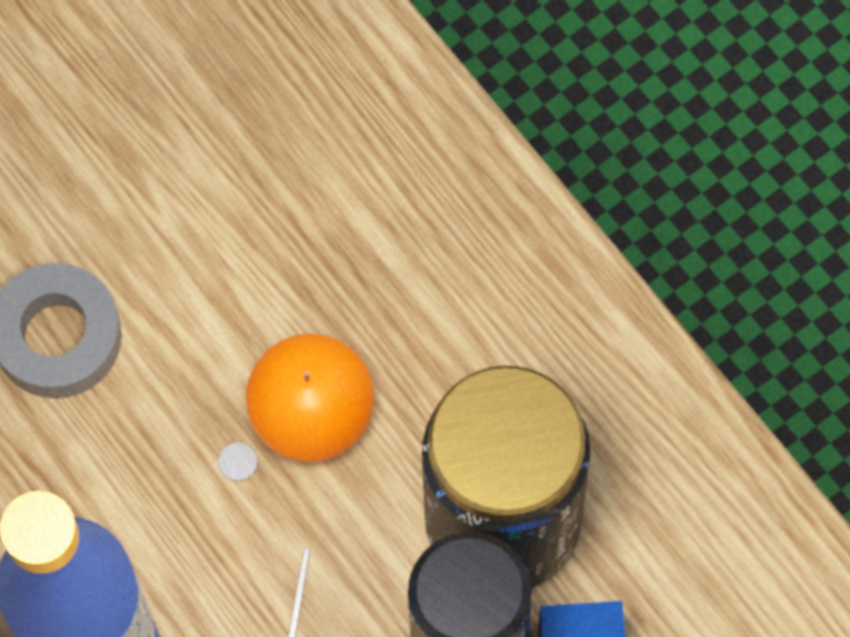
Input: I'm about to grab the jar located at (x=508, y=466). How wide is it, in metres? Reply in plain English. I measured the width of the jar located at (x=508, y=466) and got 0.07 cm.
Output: 0.07 cm can't be right. It looks like about 0.07m.
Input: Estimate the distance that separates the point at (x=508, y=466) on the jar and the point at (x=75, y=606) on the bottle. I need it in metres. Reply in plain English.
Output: That's roughly 0.2m.
